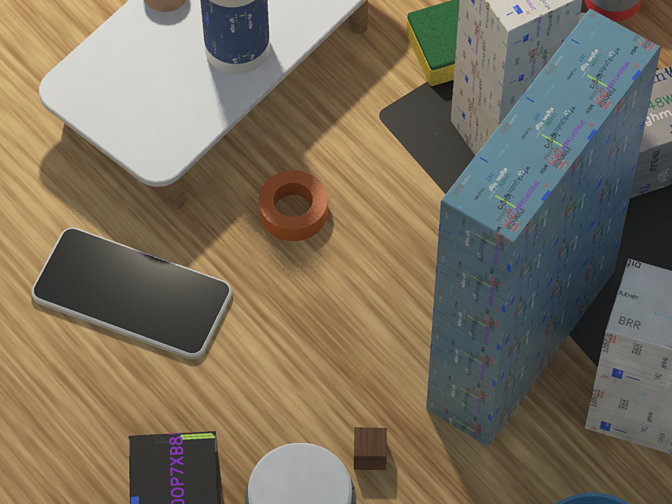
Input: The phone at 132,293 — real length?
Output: 0.15 m.
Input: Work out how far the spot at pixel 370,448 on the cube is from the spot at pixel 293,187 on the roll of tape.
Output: 0.25 m.
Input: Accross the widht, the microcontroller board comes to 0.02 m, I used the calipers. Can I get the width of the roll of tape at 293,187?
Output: 0.05 m.
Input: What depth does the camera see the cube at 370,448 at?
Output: 1.76 m.
